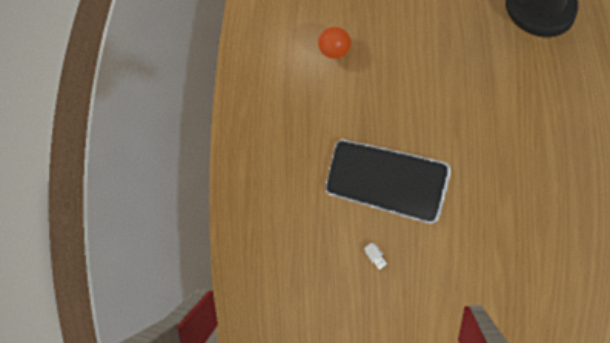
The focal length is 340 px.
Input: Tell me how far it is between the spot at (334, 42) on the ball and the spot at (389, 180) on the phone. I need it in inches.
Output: 7.2 inches
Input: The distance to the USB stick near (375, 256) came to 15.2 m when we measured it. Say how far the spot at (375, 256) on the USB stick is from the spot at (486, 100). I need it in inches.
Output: 8.7 inches
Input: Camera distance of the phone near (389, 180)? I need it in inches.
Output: 15.2 inches
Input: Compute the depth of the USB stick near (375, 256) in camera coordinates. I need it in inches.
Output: I think there's been a mix-up: it looks like 15.2 inches, not 15.2 m.
